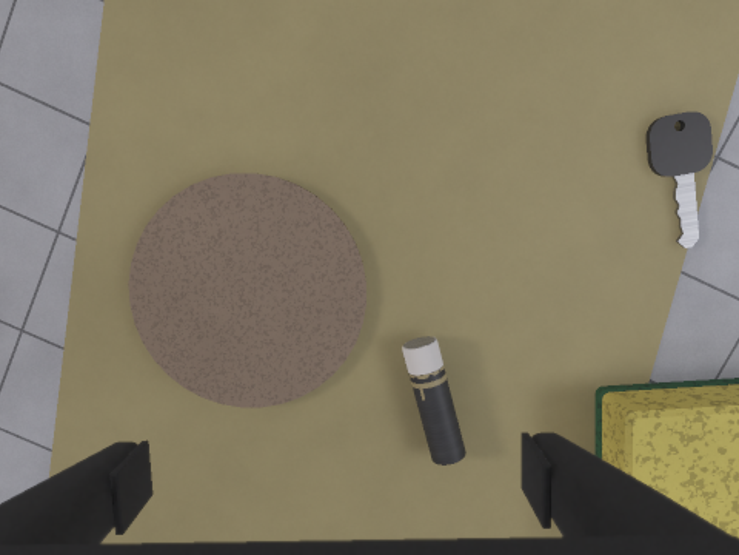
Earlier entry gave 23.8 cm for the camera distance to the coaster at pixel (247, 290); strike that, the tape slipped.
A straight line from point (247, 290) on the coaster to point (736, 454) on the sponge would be 19.2 cm long.
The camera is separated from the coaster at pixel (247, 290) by 22.6 cm.
